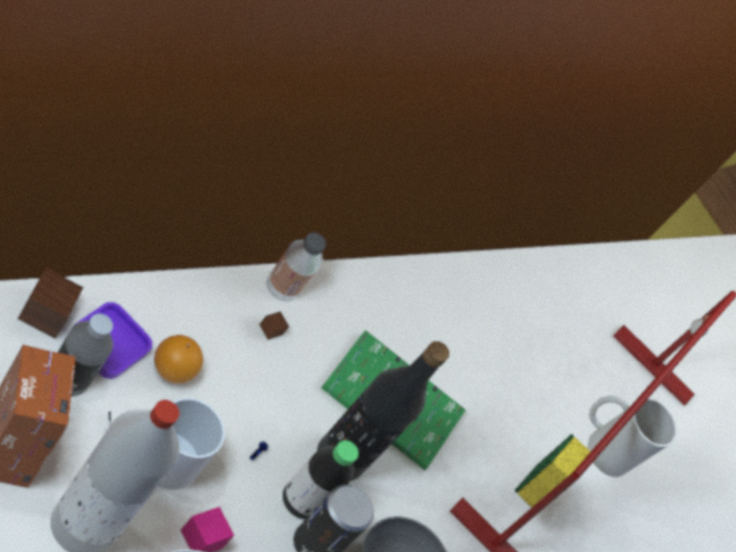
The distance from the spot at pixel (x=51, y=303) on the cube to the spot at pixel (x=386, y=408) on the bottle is 0.46 meters.
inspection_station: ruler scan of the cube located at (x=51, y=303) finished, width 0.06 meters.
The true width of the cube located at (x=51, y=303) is 0.06 meters.
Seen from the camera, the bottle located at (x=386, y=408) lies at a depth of 2.5 meters.
